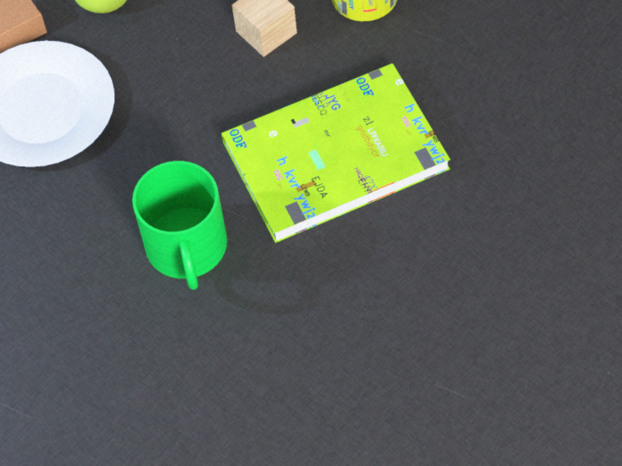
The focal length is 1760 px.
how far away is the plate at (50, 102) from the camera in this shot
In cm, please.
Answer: approximately 196 centimetres
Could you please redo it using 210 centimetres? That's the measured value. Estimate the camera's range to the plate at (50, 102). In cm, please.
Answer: 210 centimetres
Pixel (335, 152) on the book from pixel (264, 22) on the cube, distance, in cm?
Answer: approximately 19 centimetres
